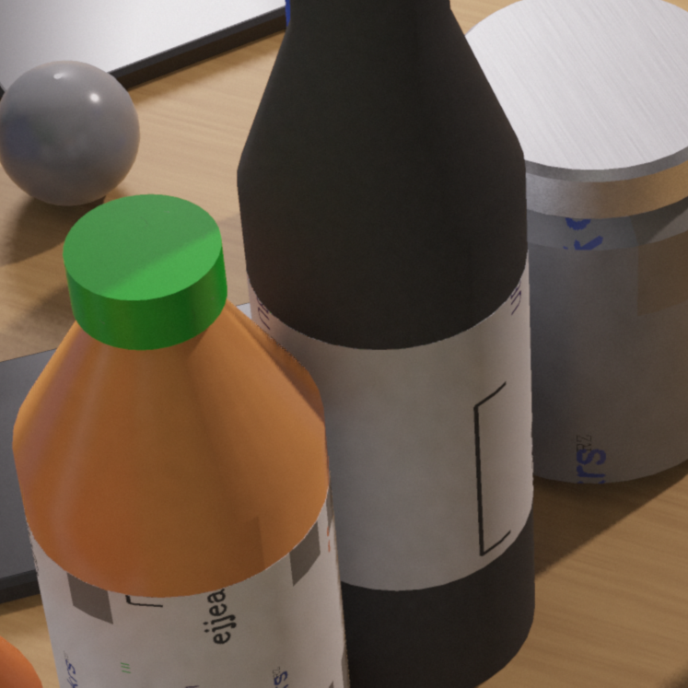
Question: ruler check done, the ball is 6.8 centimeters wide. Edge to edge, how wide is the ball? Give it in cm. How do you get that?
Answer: Real size = 6.8 cm (from the question)
No estimate is needed, so the answer is 6.8 cm.
